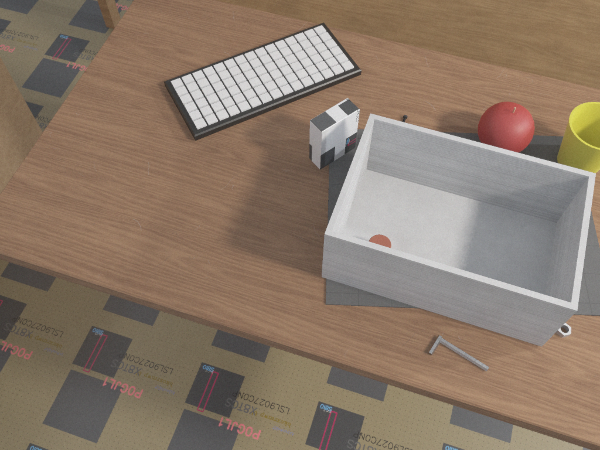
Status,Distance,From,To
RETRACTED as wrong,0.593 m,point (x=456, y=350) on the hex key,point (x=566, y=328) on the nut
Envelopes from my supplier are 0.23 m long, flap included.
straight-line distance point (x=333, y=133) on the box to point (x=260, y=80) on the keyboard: 0.204 m
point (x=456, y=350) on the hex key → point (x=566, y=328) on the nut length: 0.152 m
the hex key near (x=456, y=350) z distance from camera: 0.799 m
